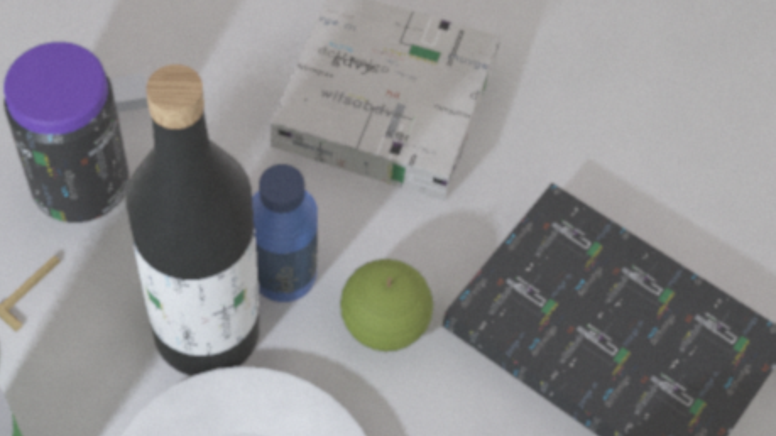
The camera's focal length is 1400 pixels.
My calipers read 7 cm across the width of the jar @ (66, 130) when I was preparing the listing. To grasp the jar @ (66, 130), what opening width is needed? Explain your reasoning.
True size = 7.0 cm, as given
No estimate is needed, so the answer is 7.0 cm.
